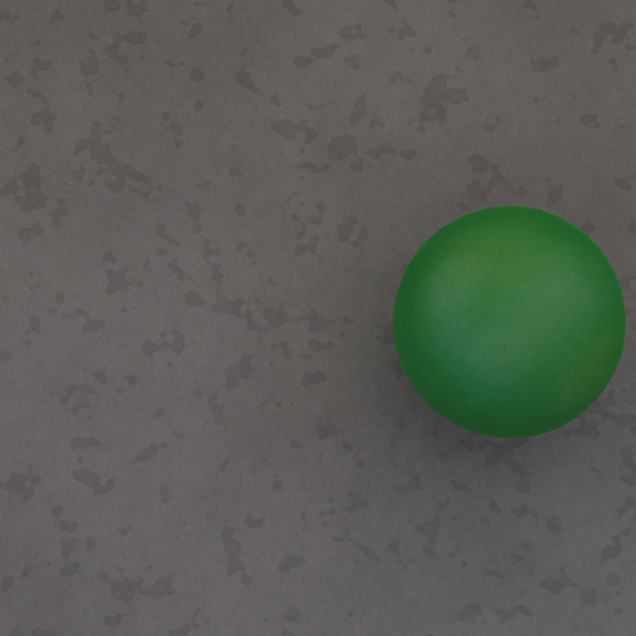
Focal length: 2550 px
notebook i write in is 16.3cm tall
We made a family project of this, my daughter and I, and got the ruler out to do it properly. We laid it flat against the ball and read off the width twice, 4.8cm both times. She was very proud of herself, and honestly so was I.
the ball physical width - 4.8cm
